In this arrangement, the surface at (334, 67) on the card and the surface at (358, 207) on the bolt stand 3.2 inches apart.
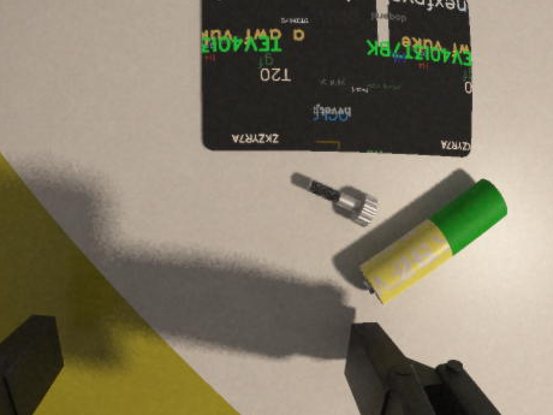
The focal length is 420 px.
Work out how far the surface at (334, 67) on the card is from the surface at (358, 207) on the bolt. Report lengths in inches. 3.2
